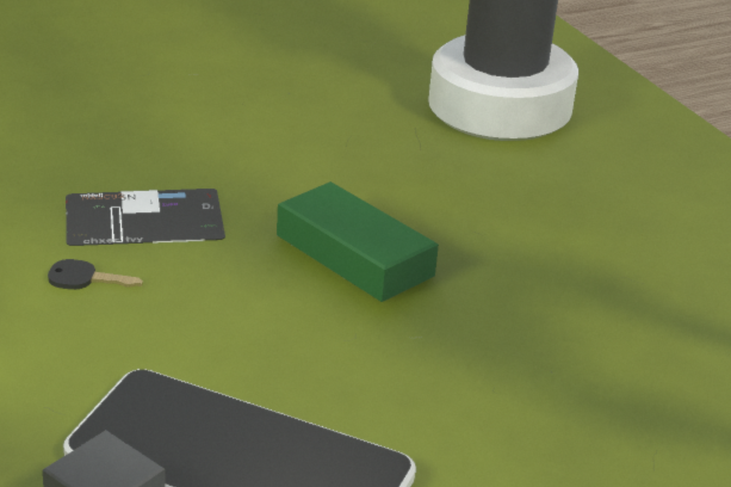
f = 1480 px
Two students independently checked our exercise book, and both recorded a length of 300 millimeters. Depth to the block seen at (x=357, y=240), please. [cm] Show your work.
Real size: about 8.6 cm
Edge pixels: (286, 201), (424, 281)
Apparent size = sqrt((424 - 286)^2 + (281 - 201)^2) = 160 px
Depth = focal length * real size / apparent size = 1480 * 8.6 / 160 = 79.5 cm
